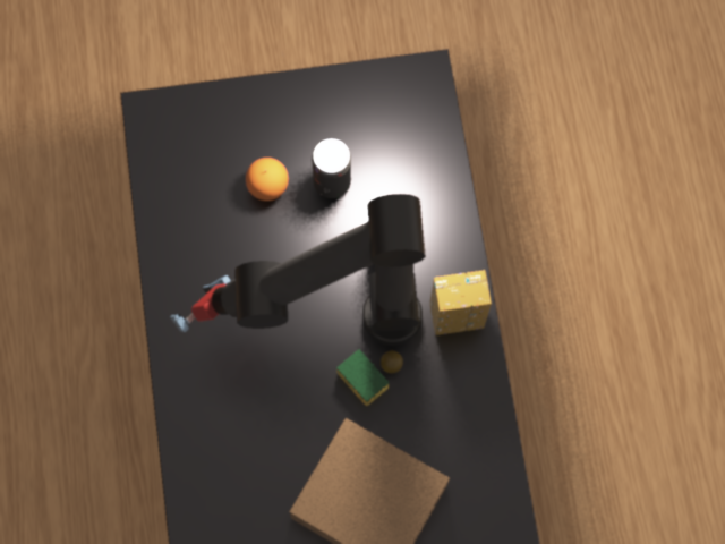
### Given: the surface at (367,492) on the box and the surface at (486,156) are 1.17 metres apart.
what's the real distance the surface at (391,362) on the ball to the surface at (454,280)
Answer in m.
0.2

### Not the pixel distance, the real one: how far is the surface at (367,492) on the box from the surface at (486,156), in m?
1.17

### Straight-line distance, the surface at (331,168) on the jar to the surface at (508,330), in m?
0.84

